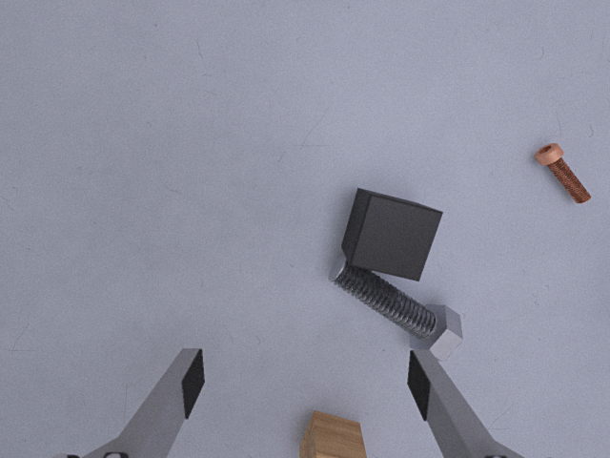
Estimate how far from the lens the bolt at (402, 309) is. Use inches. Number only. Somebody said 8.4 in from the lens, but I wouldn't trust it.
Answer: 7.2
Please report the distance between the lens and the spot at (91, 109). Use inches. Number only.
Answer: 7.1
